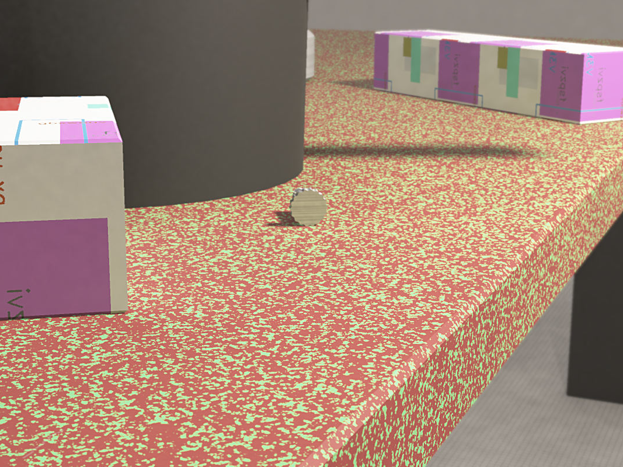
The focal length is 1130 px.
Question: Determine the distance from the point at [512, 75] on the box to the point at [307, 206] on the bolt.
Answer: Roughly 300 mm

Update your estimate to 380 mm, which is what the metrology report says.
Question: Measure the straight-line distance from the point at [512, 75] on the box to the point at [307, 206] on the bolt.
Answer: 380 mm

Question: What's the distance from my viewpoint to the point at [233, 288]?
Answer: Roughly 373 mm

